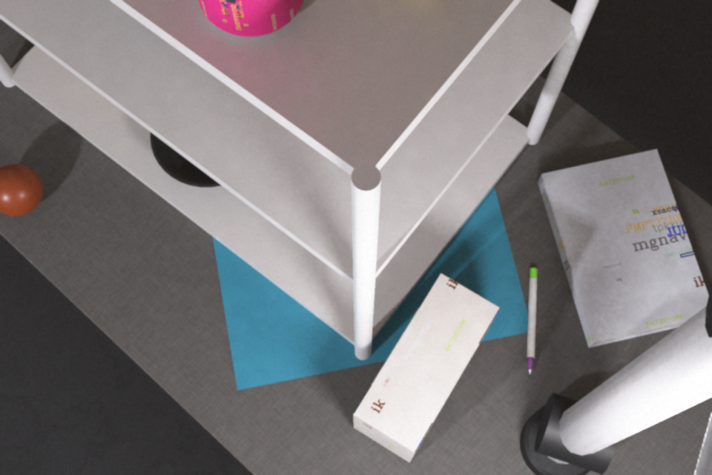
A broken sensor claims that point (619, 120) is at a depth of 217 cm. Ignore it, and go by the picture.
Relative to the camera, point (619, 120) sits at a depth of 184 cm.
